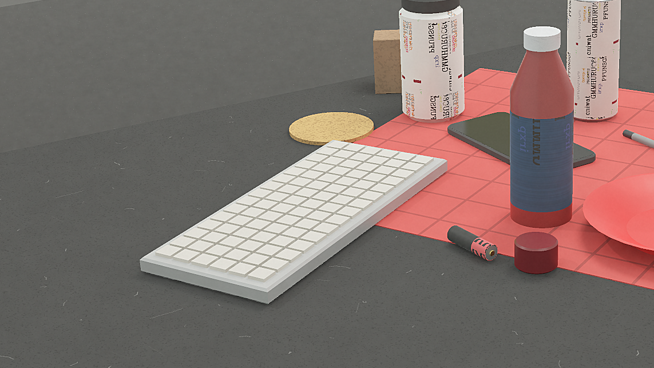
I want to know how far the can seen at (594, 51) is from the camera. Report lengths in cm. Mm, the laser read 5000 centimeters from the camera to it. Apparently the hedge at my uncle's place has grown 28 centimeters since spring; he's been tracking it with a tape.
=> 5000 centimeters can't be right. It looks like about 133 centimeters.
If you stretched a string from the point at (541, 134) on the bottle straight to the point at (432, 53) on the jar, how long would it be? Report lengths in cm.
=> The distance is about 27.9 centimeters.
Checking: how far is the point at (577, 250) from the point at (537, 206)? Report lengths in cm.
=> Estimated: 5.8 centimeters.
